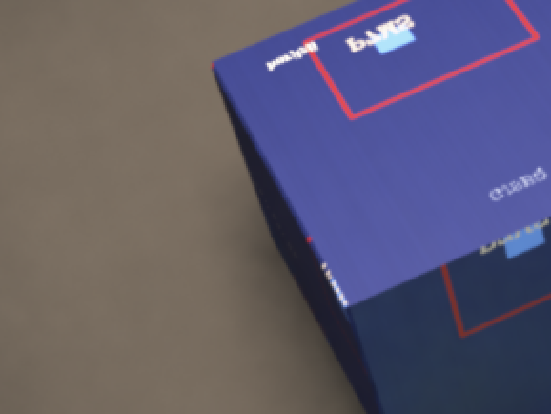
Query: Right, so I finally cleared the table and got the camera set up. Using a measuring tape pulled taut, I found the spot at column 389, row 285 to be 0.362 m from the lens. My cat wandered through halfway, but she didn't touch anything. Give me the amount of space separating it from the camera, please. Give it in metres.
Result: 0.362 m
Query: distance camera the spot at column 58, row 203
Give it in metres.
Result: About 0.458 m
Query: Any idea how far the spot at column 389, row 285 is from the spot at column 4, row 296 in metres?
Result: About 0.117 m
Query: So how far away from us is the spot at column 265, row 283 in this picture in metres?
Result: About 0.446 m
